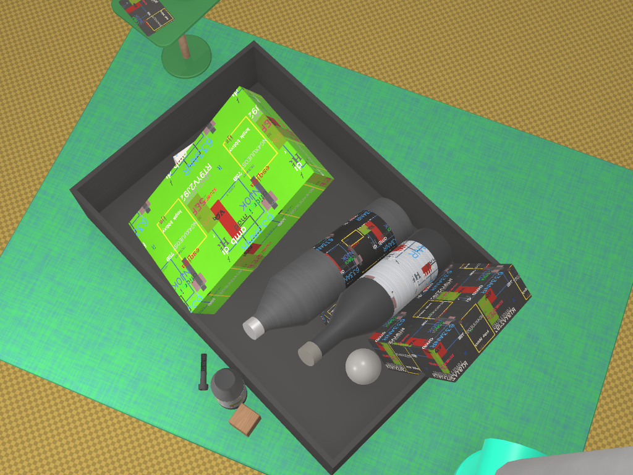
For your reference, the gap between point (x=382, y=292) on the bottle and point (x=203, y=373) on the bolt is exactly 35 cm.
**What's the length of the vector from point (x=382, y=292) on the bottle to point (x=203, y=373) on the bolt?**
You said it's 35 cm.

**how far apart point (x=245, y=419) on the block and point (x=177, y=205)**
I get 36 cm.

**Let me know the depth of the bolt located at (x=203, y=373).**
Depth: 143 cm.

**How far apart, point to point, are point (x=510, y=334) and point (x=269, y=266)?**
It comes to 43 cm.

